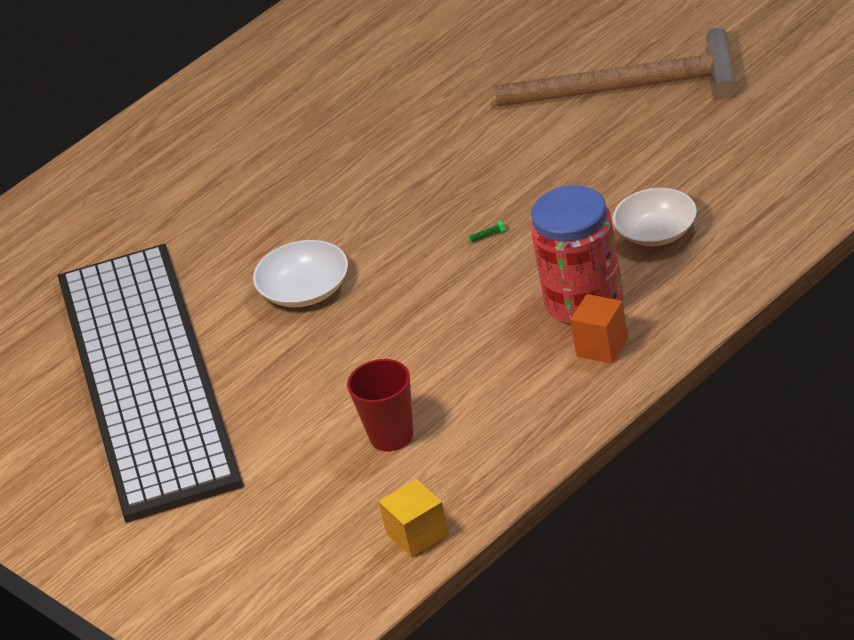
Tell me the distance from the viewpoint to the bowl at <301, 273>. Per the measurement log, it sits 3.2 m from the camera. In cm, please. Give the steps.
Depth ≈ 320.0 cm (given)
There's nothing to calculate: the depth is 320.0 cm.
